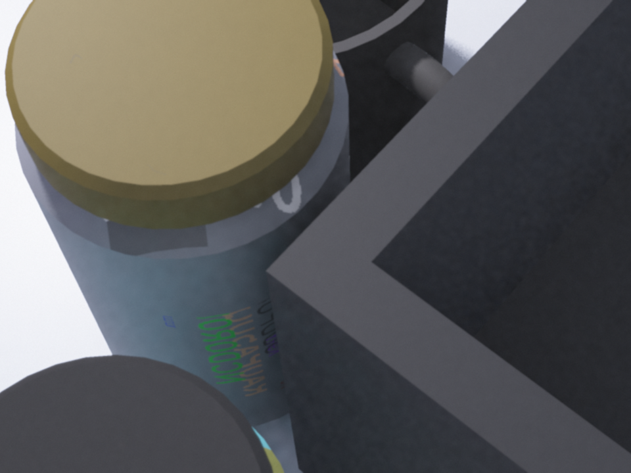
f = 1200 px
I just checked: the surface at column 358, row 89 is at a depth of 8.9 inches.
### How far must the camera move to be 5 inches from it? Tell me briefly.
It works out to 3.9 inches.

